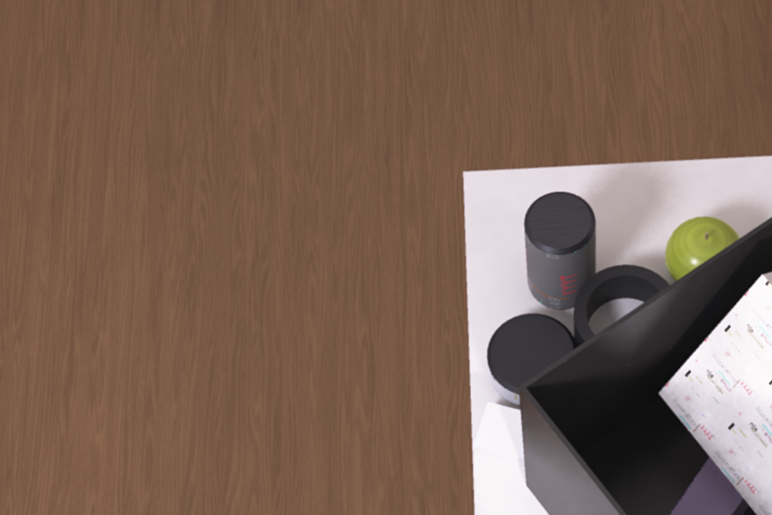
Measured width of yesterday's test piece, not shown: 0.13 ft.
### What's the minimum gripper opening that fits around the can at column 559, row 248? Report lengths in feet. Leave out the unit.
0.2

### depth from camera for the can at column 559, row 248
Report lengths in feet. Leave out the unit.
6.8

